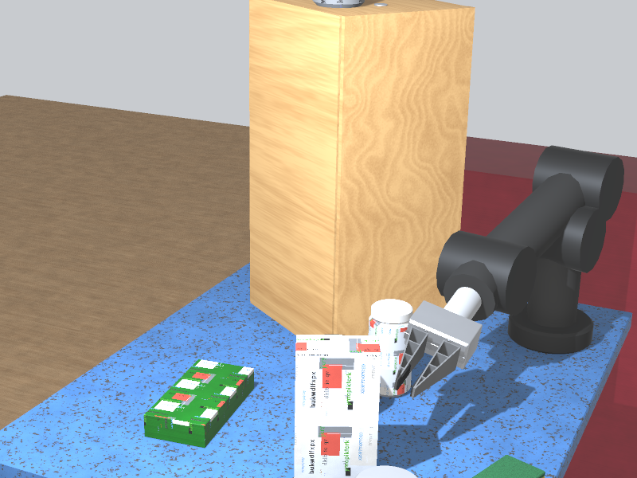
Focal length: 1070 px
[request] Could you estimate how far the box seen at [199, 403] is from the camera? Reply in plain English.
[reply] The box seen at [199, 403] sits 1.45 metres from the camera.
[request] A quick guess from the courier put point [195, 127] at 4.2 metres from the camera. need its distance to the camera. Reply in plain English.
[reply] Point [195, 127] sits 6.53 metres from the camera.
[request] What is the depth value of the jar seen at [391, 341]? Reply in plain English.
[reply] The depth of the jar seen at [391, 341] is 1.51 metres.
